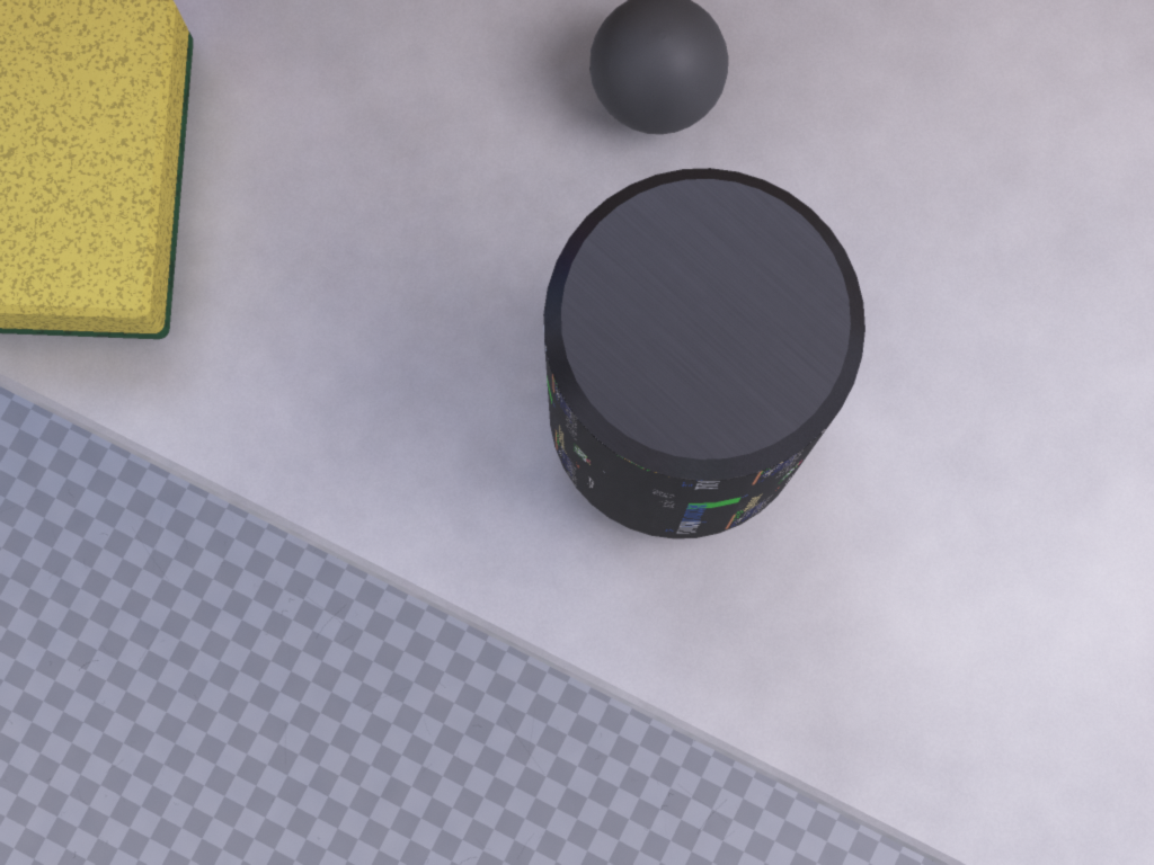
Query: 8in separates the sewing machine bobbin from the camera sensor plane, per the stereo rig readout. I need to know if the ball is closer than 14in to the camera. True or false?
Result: False.
